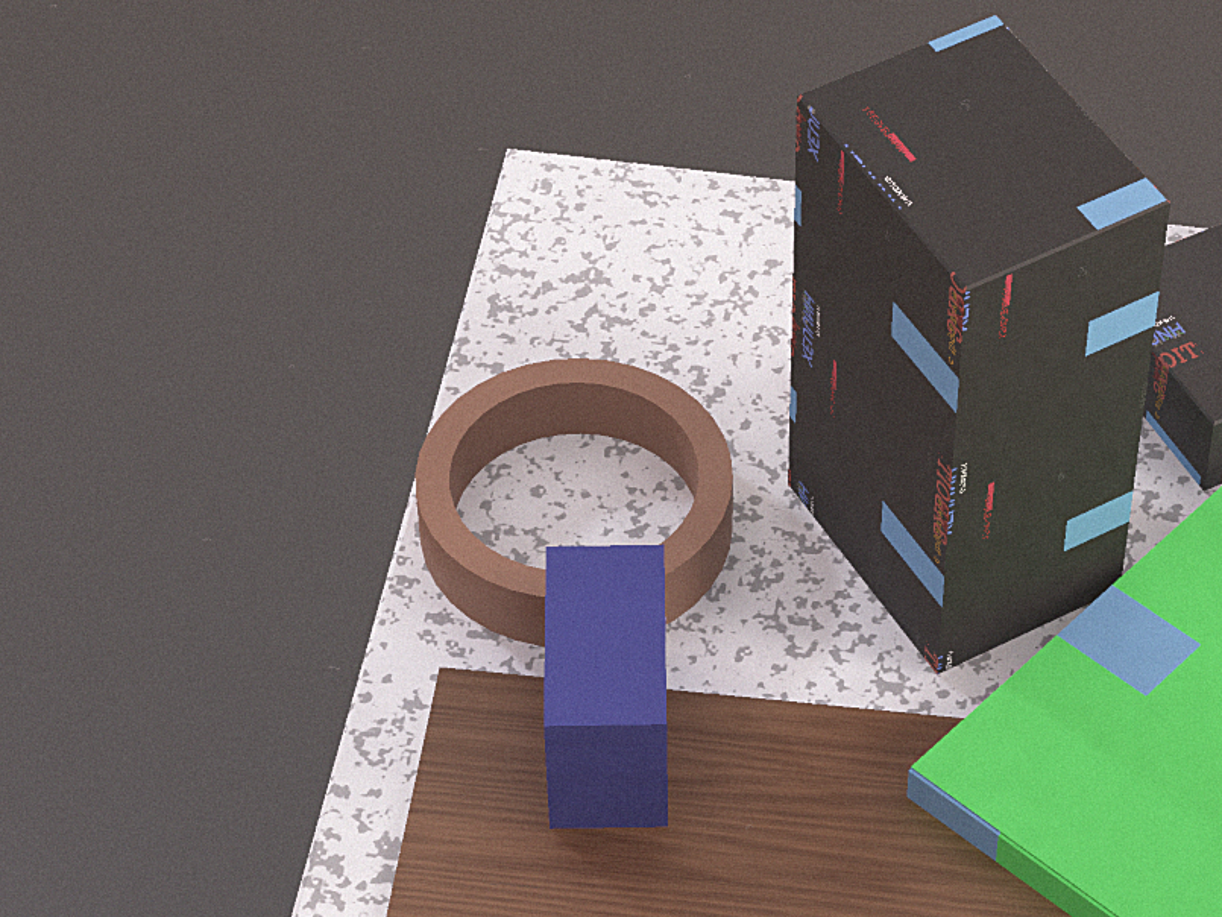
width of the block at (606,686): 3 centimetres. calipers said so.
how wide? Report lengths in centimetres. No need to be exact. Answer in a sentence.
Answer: The block at (606,686) measures 3 centimetres across.
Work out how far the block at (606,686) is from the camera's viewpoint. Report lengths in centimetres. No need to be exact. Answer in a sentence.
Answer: The z-distance from the camera to the block at (606,686) is 96 centimetres.
